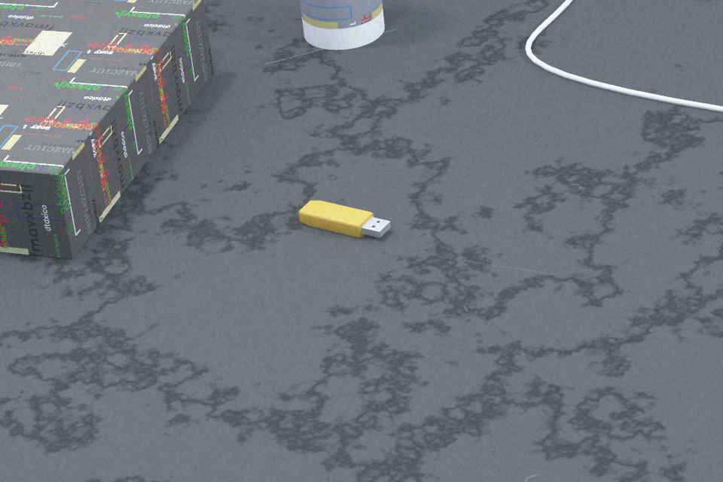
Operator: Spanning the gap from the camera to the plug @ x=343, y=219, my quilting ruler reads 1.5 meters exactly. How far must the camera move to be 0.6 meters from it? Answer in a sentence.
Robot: That comes to 0.9 meters.
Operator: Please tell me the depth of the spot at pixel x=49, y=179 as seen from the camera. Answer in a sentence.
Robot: In camera coordinates, the spot at pixel x=49, y=179 has a depth of 1.48 meters.
